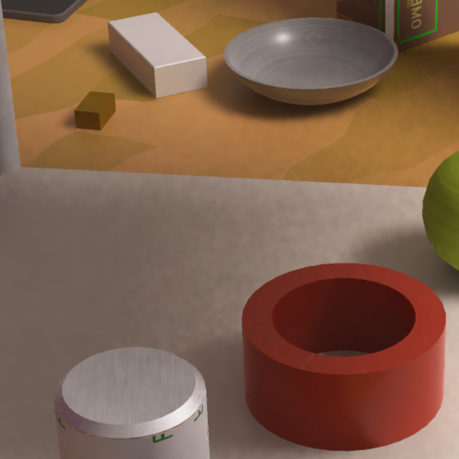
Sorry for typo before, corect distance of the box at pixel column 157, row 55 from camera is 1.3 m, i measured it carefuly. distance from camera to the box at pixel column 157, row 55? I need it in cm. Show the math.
Depth ~ 130.0 cm (your figure)
So the depth is 130.0 cm.
